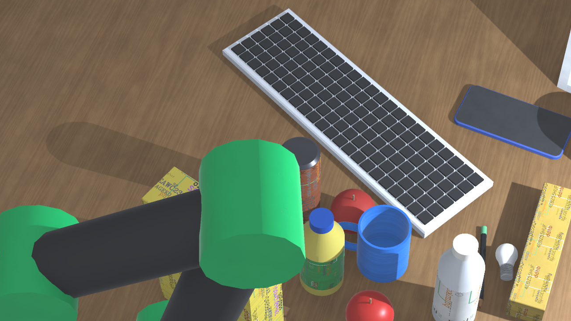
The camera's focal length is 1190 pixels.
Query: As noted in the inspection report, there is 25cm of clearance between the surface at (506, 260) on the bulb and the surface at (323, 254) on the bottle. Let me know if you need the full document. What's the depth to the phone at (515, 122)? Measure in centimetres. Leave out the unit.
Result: 168.5
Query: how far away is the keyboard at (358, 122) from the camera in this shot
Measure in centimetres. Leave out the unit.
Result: 168.1
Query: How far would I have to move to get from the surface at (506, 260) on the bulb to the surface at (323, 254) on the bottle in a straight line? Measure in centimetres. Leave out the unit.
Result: 25
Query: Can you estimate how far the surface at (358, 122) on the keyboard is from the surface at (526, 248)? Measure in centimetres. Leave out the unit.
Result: 30.7
